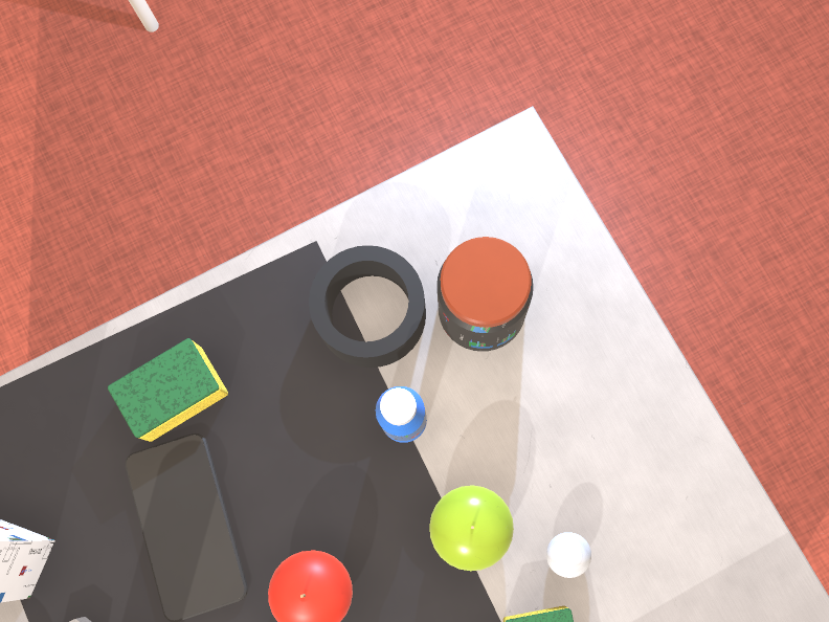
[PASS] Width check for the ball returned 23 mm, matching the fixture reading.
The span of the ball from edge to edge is 23 mm.
